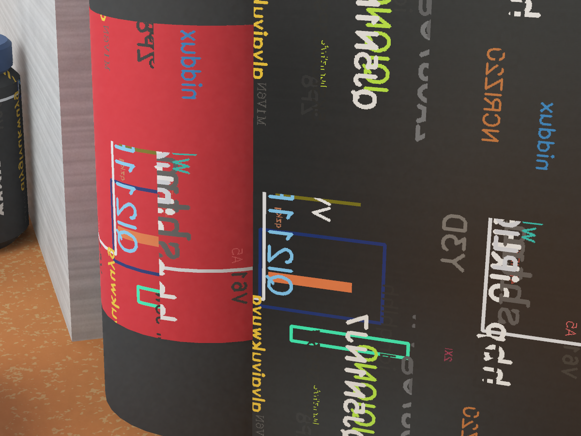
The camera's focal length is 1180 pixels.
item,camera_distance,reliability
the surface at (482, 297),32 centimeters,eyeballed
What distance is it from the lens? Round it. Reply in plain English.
29 centimeters or so.
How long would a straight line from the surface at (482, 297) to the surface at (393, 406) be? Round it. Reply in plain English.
Straight line: 4 centimeters.
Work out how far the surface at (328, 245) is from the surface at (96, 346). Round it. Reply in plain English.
I get 25 centimeters.
